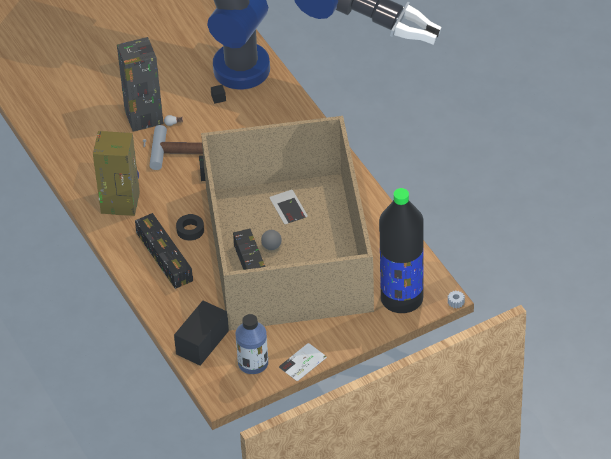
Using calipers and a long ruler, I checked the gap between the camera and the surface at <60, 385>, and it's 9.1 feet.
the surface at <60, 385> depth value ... 9.1 feet
